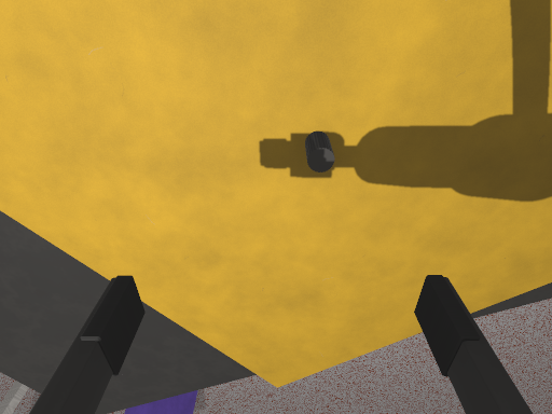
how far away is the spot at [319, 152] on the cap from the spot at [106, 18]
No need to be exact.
About 6 in.
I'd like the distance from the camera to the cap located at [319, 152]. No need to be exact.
About 8 in.
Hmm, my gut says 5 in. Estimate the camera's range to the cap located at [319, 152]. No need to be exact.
About 8 in.
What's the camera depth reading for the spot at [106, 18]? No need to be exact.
About 8 in.
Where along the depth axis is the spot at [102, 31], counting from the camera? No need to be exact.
About 8 in.
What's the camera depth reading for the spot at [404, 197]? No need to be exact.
About 11 in.
